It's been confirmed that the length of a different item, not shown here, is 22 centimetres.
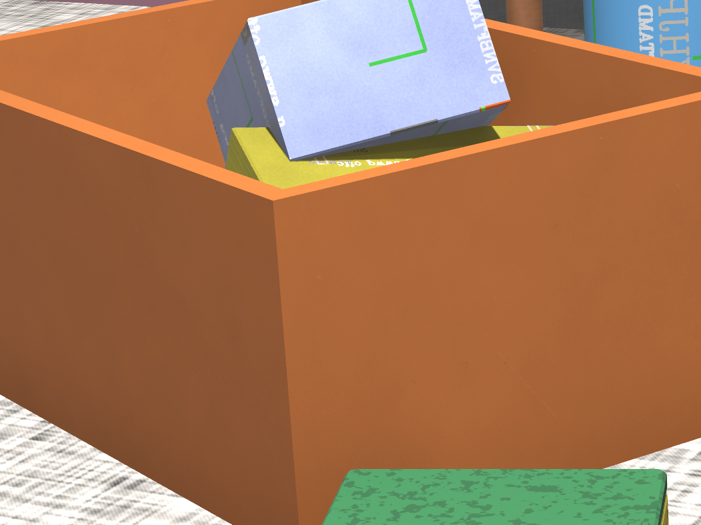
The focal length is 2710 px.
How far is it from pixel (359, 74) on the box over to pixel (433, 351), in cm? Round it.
roughly 12 centimetres

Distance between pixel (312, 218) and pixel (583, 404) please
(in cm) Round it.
roughly 13 centimetres

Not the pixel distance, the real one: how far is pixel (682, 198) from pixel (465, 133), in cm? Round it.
roughly 10 centimetres

